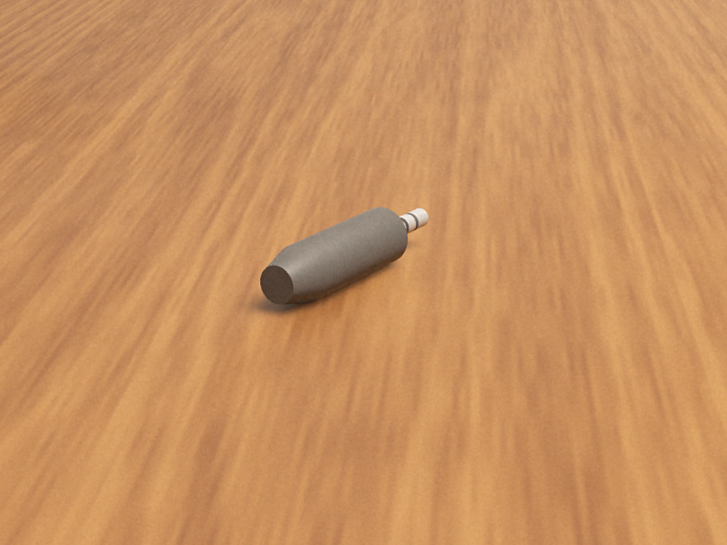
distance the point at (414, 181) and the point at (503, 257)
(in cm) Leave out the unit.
6.2

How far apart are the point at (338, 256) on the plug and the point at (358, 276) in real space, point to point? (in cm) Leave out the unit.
0.8

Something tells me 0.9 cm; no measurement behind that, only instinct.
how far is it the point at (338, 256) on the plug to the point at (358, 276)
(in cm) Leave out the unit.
0.8

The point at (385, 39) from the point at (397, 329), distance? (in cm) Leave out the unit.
28.8

